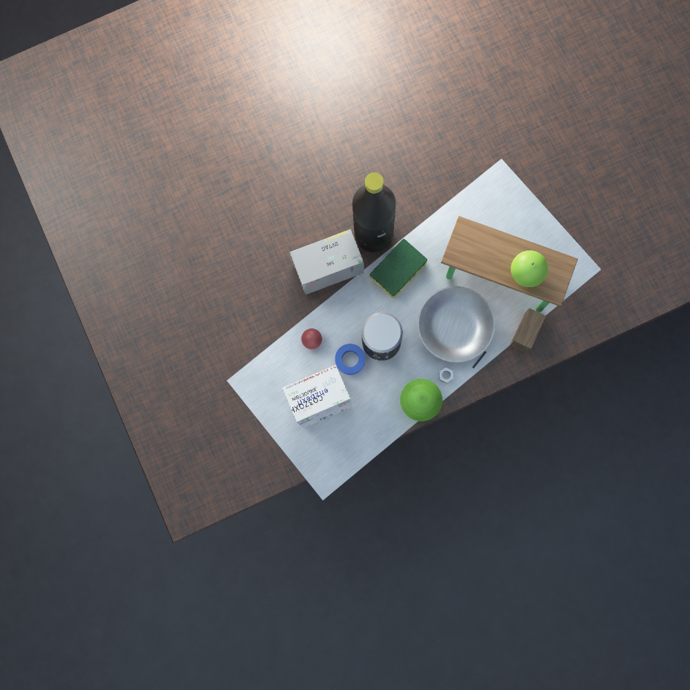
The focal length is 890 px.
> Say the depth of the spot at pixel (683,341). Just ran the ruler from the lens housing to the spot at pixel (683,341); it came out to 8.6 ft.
8.6 ft
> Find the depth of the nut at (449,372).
approximately 5.5 ft
